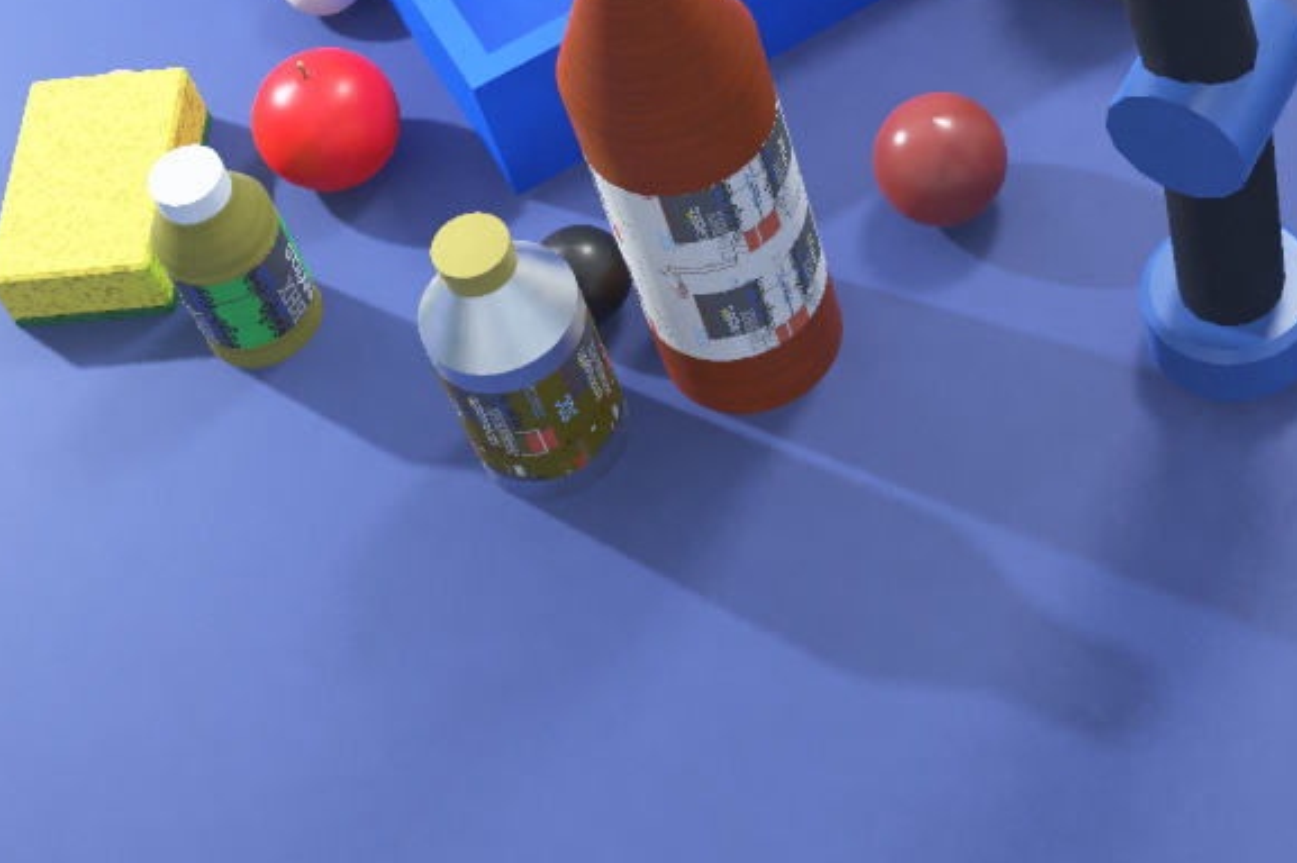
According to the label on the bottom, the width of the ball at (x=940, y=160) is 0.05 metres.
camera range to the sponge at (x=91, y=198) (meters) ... 1.16
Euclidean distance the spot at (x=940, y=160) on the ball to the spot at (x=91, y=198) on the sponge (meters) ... 0.34
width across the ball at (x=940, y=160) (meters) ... 0.05
